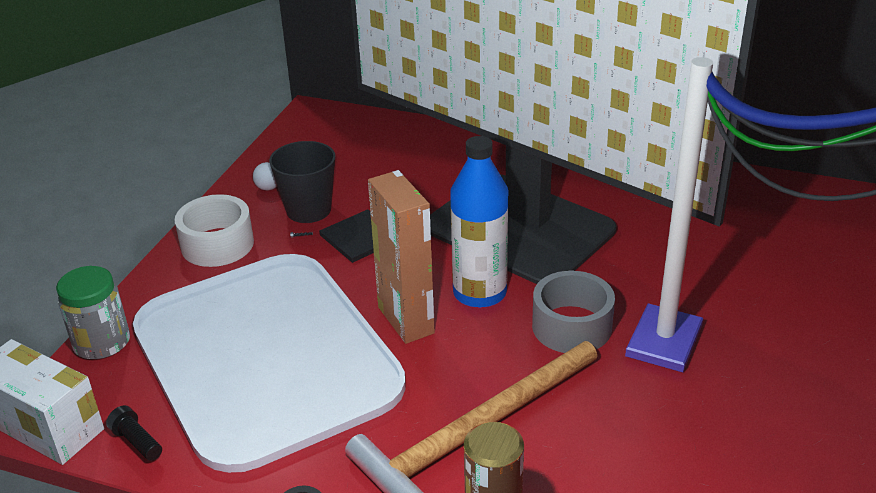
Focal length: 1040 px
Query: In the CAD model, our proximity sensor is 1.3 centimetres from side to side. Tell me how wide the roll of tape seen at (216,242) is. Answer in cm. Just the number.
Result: 9.3
